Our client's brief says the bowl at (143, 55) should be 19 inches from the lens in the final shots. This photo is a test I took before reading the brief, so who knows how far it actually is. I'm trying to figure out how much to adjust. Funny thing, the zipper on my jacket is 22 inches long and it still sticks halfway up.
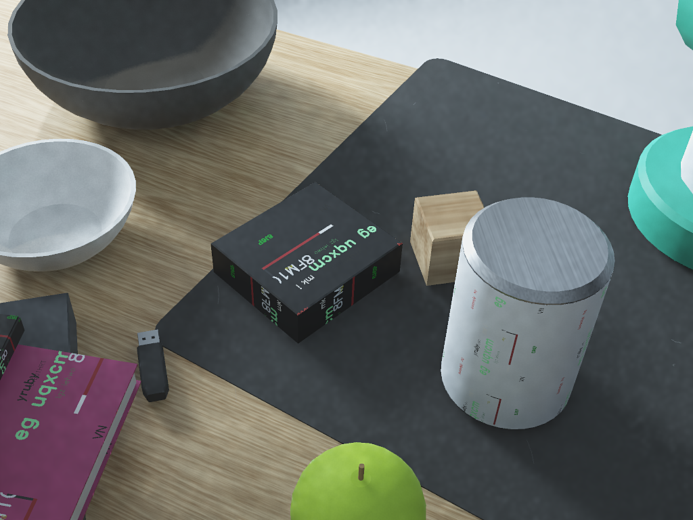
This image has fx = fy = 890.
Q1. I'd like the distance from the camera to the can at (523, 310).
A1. 16.5 inches

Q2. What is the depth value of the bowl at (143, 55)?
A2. 28.8 inches

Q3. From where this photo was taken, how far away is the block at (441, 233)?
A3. 21.2 inches

